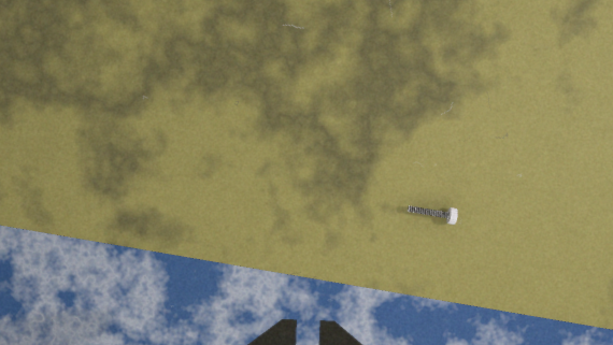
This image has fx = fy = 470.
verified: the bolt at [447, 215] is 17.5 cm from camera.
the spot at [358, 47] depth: 17.6 cm
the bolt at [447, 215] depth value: 17.5 cm
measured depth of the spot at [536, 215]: 17.7 cm
